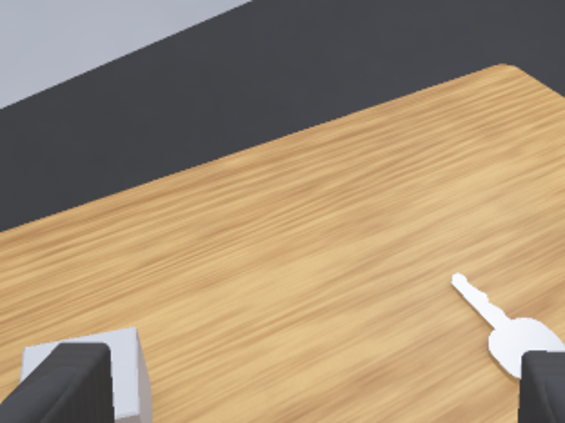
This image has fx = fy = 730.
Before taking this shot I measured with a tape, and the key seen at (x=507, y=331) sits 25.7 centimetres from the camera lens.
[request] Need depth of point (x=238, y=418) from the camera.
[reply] approximately 24.3 centimetres
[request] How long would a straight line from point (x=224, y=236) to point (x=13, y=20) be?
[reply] approximately 211.4 centimetres
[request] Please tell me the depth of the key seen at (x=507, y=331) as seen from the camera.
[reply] 25.7 centimetres
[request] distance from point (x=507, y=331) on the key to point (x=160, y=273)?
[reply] approximately 13.3 centimetres
